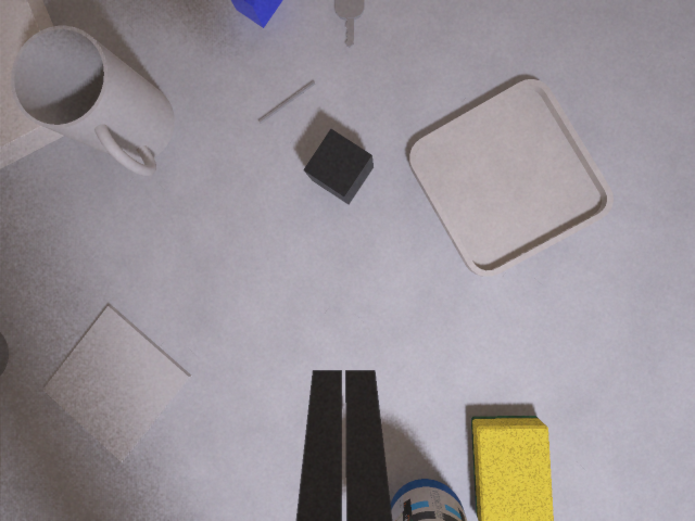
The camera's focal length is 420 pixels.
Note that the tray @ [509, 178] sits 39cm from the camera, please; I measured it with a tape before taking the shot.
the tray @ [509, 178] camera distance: 39cm
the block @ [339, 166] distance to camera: 36cm
